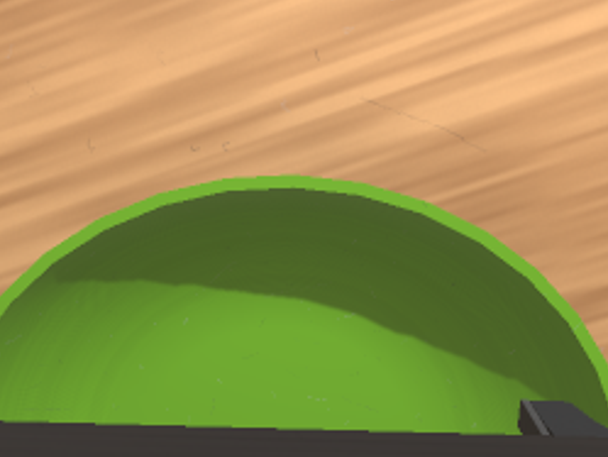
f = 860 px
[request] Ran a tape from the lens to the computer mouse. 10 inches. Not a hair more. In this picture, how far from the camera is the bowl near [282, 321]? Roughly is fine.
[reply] 9 inches.
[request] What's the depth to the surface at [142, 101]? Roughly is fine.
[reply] 9 inches.
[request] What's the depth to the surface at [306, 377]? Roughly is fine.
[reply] 10 inches.
